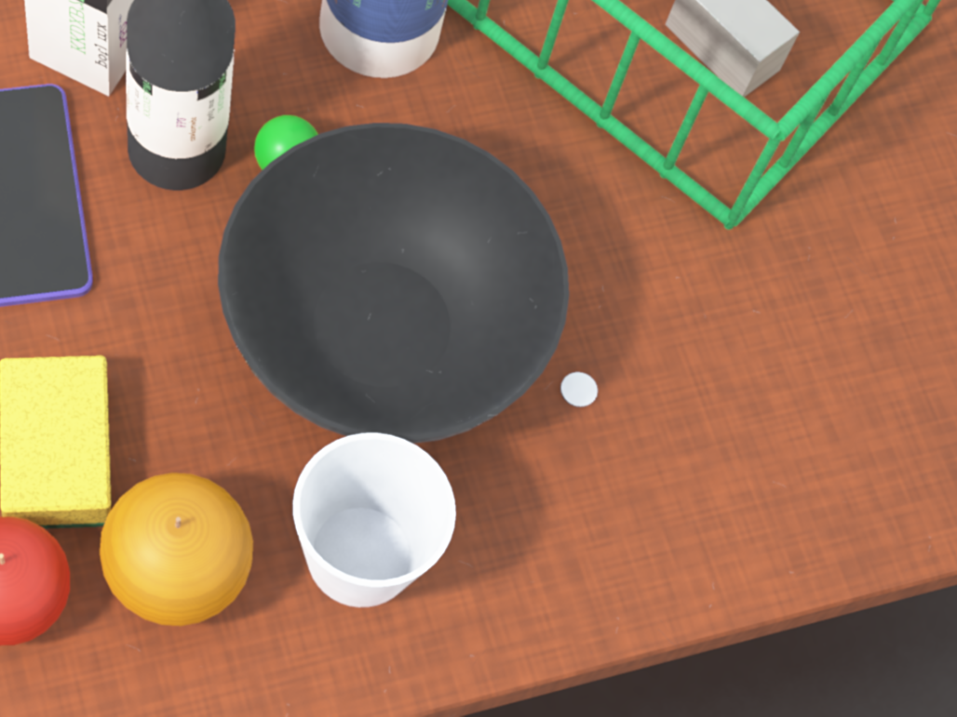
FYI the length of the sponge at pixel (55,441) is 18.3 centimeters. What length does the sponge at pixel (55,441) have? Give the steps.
Actual size = 18.3 cm (as stated)
So the length is 18.3 cm.
